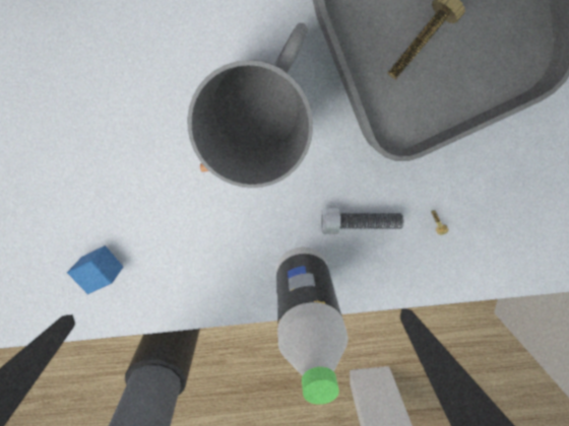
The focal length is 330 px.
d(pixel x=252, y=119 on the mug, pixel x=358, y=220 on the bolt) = 16.3 cm
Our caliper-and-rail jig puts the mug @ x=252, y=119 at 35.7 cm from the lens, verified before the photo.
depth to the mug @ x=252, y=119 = 35.7 cm
